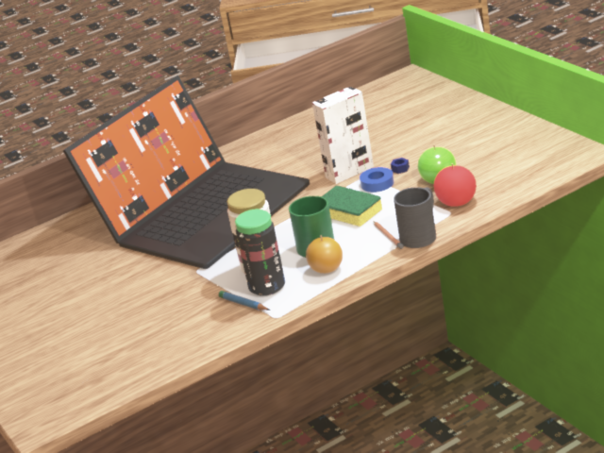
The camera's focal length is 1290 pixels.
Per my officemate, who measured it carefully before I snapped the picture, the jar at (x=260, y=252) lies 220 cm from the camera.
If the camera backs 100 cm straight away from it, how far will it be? 320 cm
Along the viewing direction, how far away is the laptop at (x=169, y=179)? 259 cm
